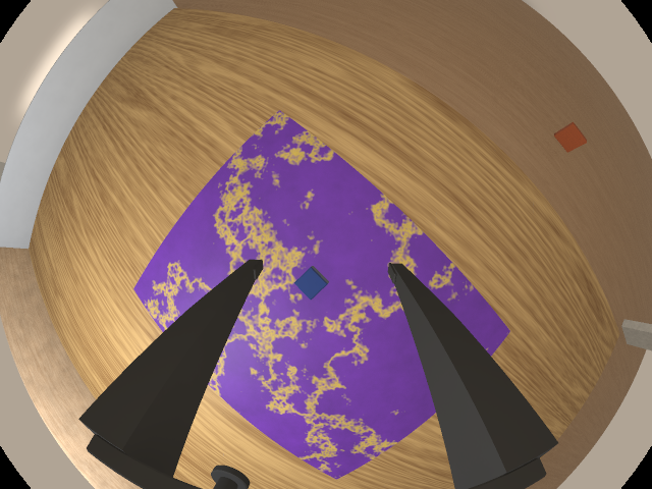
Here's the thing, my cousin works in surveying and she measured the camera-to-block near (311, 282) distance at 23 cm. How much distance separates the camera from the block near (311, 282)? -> 23 cm
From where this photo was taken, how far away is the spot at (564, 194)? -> 79.4 cm
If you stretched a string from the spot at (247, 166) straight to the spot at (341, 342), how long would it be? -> 23.3 cm
